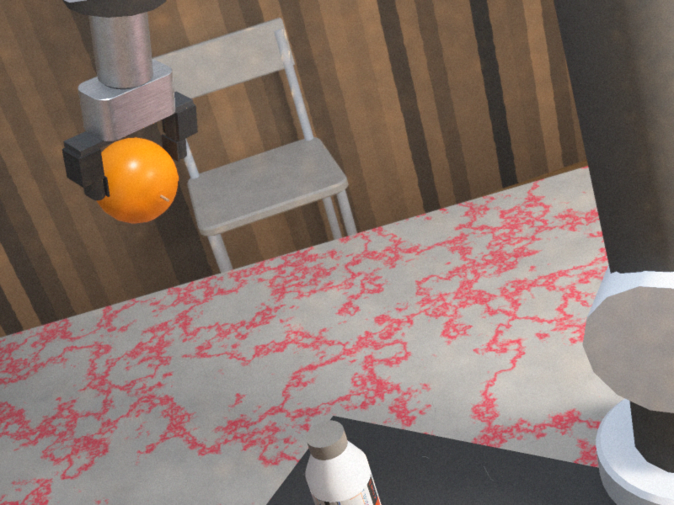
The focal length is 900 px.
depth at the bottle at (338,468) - 685mm
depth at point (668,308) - 580mm
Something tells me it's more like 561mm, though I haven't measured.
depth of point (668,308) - 580mm
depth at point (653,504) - 664mm
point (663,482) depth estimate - 671mm
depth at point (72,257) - 2967mm
